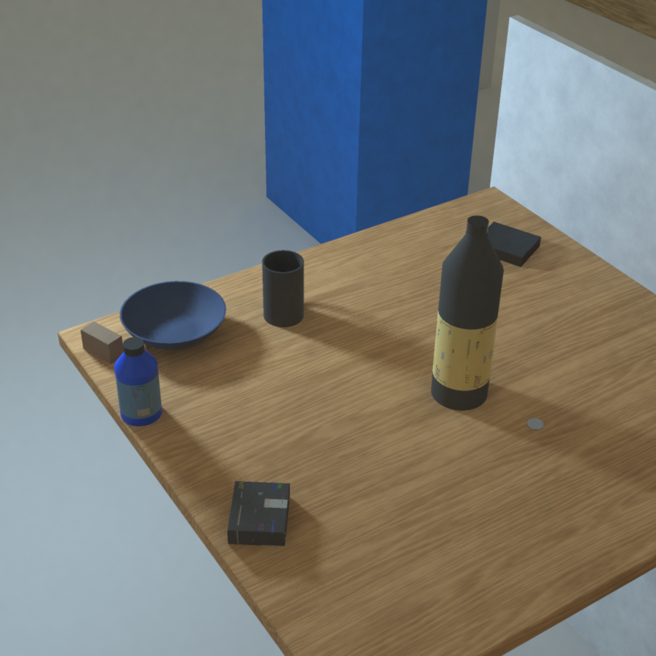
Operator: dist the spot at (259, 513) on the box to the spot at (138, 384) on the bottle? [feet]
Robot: about 0.9 feet
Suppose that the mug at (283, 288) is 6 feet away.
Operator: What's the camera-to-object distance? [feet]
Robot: 6 feet
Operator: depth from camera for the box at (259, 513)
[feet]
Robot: about 4.9 feet
